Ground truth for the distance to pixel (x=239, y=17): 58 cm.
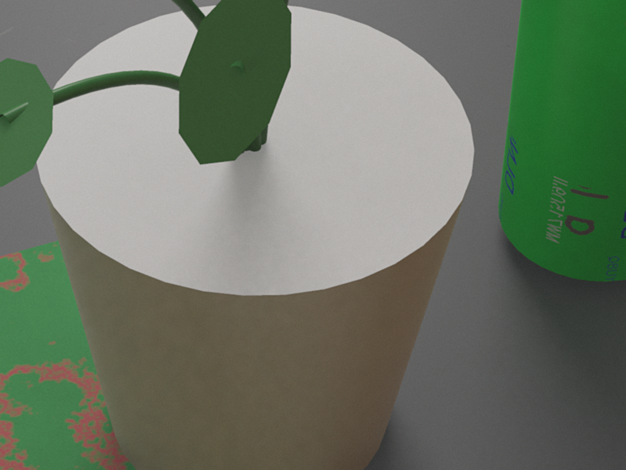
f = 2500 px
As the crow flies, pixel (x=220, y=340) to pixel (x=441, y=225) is 7 cm.
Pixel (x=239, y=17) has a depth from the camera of 58 cm.
